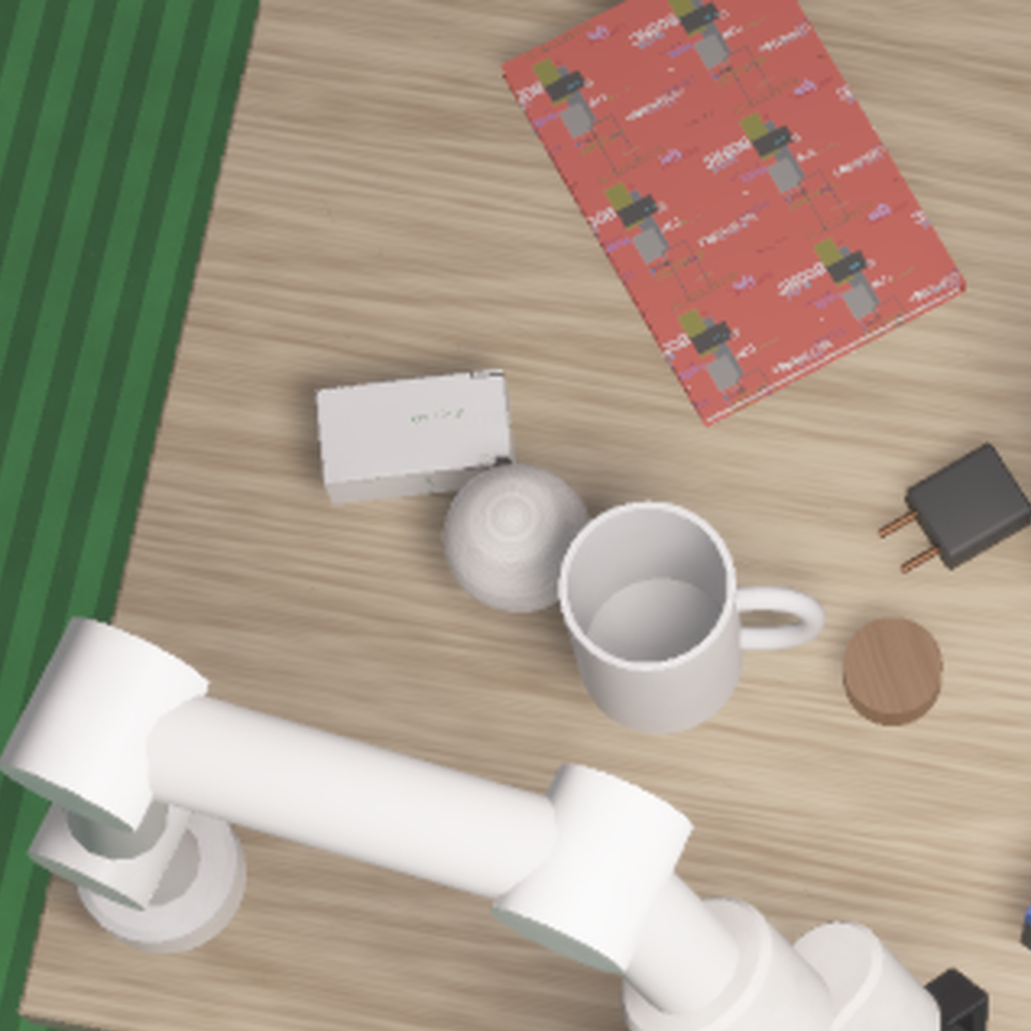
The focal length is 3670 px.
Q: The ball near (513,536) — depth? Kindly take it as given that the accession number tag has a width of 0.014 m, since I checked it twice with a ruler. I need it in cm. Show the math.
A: True span ~ 5.3 cm
Edge pixels: (448, 511), (563, 556)
Span in the image = sqrt((563 - 448)**2 + (556 - 511)**2) = 123 px
Depth = focal length * true span / span in the image = 3670 * 5.3 / 123 = 158.1 cm
